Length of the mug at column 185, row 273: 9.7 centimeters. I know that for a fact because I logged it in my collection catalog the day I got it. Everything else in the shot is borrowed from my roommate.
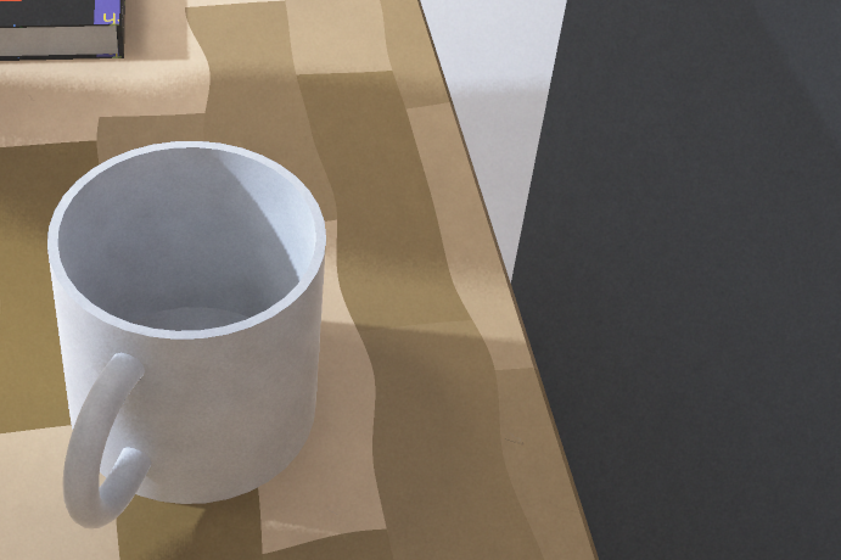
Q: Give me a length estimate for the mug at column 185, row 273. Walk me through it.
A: True span ≈ 9.7 cm (from the question)
There's nothing to calculate: the length is 9.7 cm.
